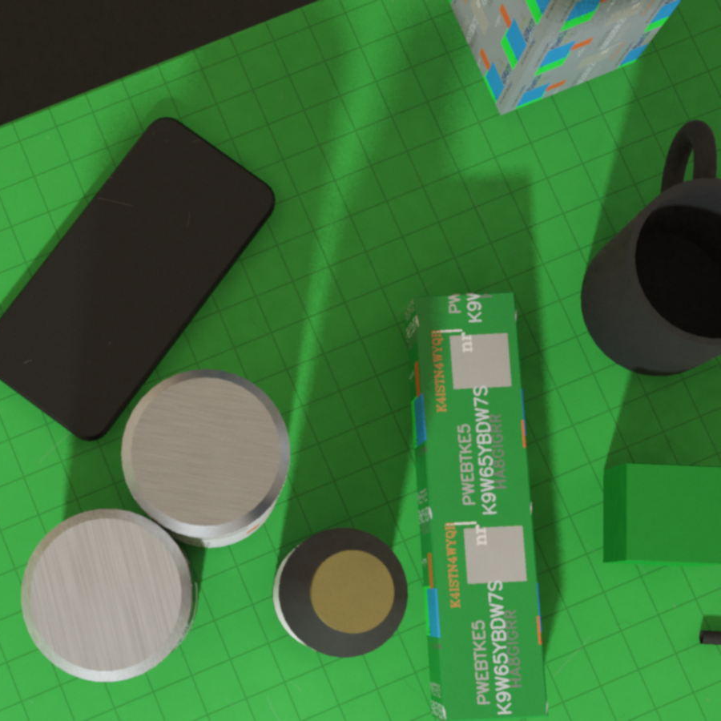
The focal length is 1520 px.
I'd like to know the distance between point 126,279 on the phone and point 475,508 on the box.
Around 7.6 inches.

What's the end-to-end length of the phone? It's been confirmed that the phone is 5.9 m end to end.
I think there's been a mix-up: it looks like 5.9 inches, not 5.9 m.

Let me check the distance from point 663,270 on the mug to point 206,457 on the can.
~10.4 inches

